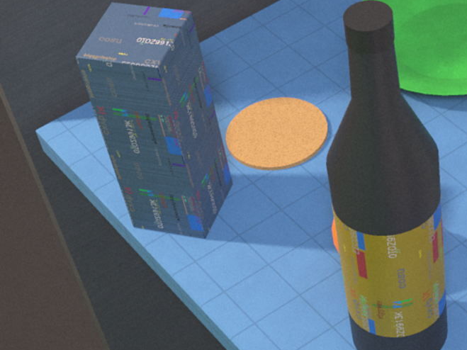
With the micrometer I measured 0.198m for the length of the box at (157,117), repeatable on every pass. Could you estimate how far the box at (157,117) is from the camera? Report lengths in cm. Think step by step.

True size ~ 19.8 cm (given)
Edges: (126, 4), (181, 235)
Size in pixels = sqrt((181 - 126)**2 + (235 - 4)**2) = 237 px
Focal length ~ 1210 px
Depth = focal length * true size / size in pixels = 1210 * 19.8 / 237 = 101.1 cm
